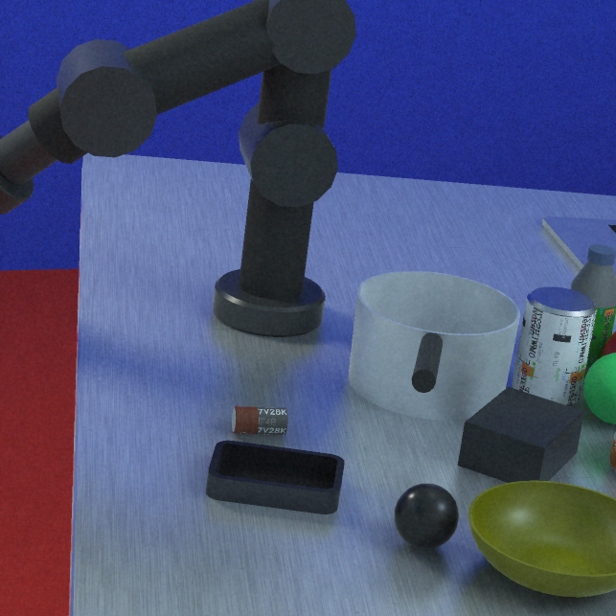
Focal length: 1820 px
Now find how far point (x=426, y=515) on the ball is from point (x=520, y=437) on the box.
Looks like 0.19 metres.

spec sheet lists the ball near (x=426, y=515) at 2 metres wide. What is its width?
About 0.06 metres, going by the photo. Is 2 metres a typo?

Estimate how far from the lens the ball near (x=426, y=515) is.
Maybe 1.55 metres.

